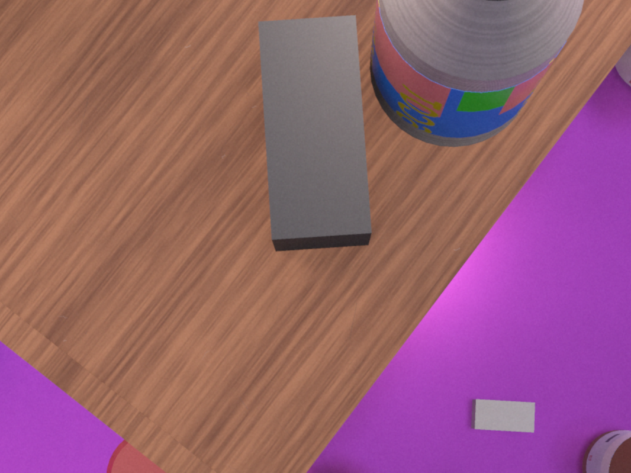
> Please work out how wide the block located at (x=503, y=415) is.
2.2 cm
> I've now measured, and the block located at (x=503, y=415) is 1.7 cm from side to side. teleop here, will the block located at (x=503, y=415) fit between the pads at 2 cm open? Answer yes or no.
Yes
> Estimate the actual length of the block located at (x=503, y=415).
3.7 cm
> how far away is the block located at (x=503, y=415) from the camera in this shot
70.2 cm
